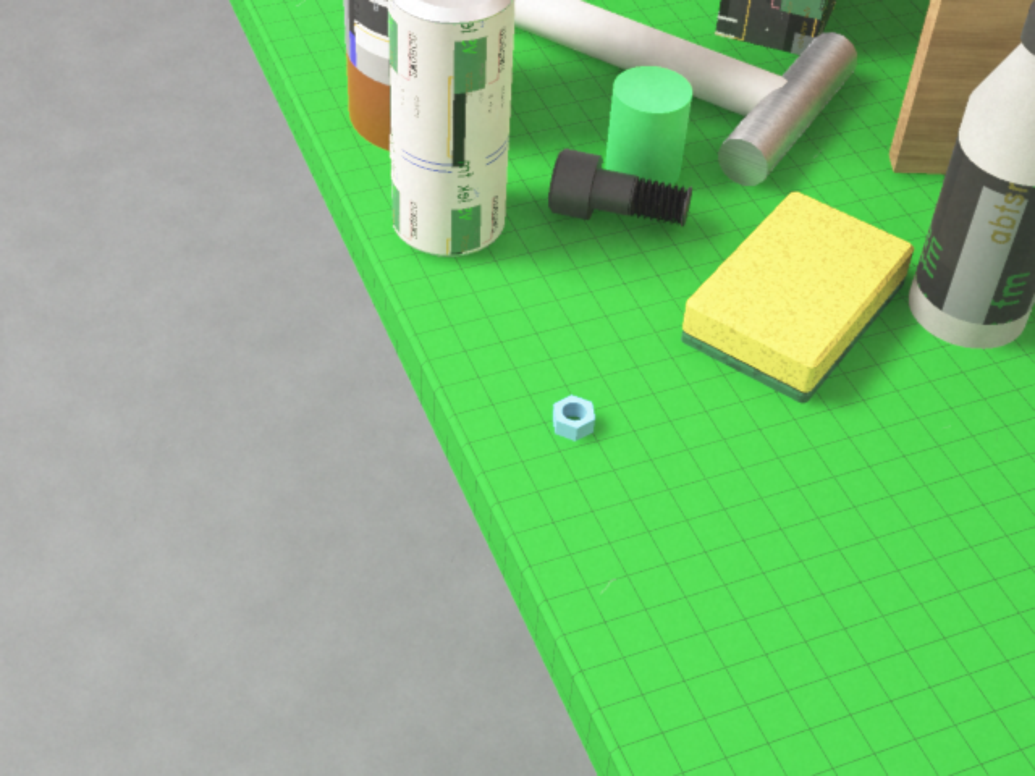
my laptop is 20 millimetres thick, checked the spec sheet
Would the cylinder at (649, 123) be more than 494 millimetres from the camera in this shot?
yes
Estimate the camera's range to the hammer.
around 798 millimetres
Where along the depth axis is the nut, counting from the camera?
around 645 millimetres
